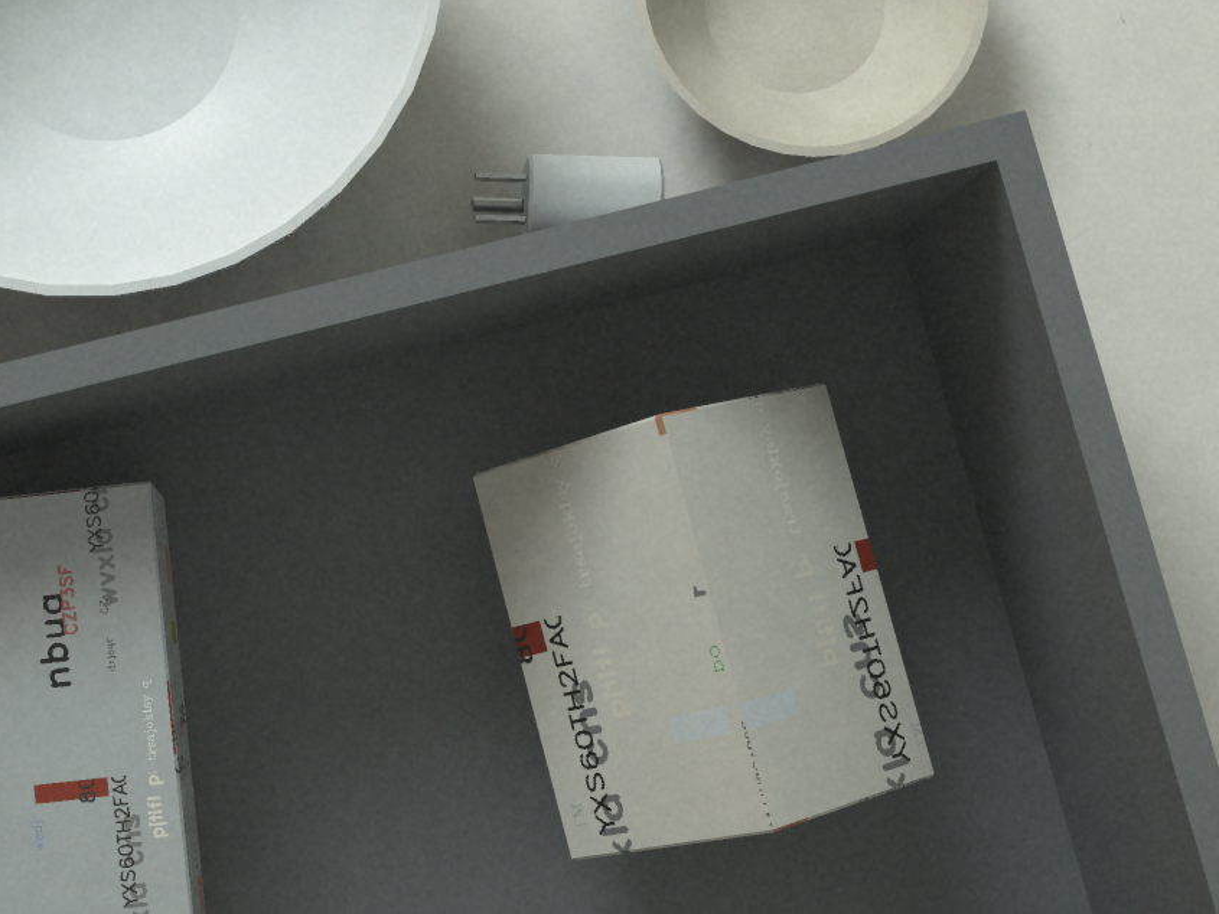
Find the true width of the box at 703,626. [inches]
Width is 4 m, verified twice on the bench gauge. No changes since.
Roughly 4 inches. The 4 m figure must have the wrong number or unit.

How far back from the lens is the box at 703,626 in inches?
27.4 inches.

